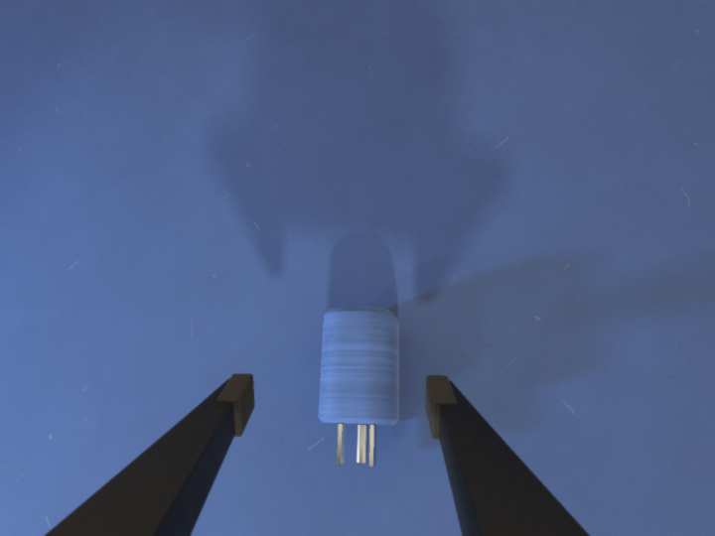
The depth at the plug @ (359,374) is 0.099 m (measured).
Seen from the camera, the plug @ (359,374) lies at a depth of 0.099 m.
